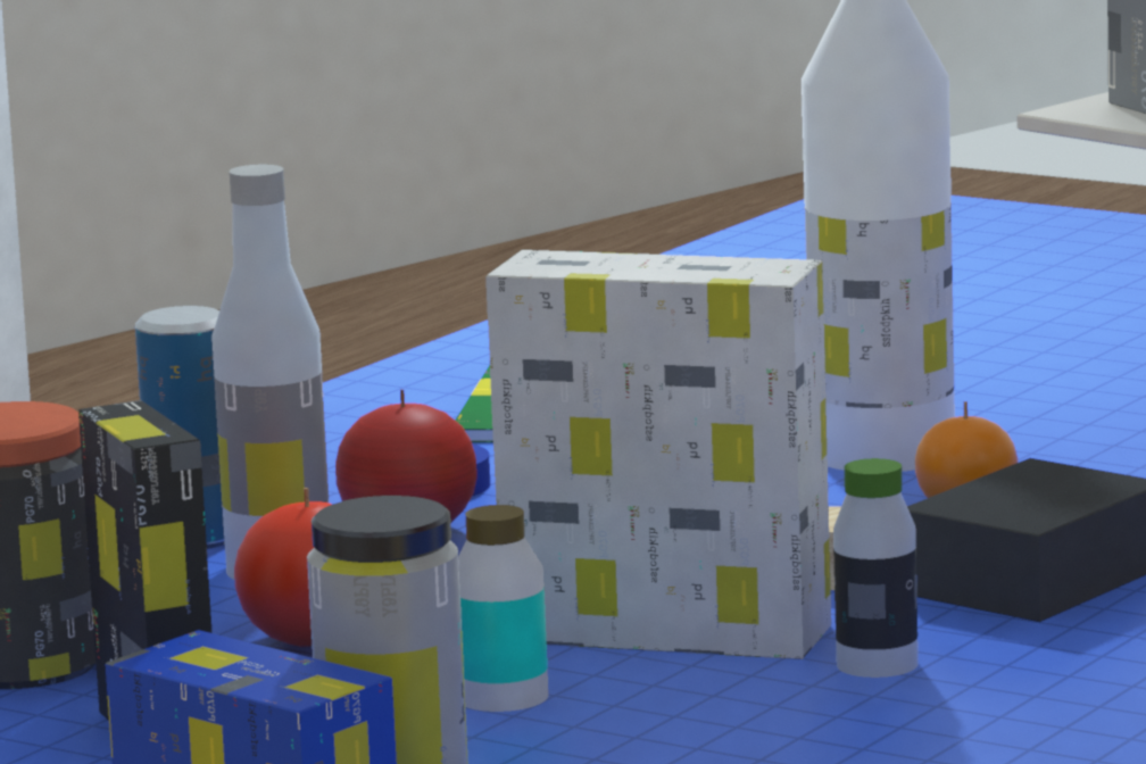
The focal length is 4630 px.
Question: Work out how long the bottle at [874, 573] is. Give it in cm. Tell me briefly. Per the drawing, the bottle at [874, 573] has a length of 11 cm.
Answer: Using the given value, 11 cm.

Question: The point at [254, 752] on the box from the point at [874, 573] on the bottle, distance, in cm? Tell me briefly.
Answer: Straight line: 38 cm.

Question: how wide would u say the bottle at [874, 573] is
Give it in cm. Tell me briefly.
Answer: 4 cm

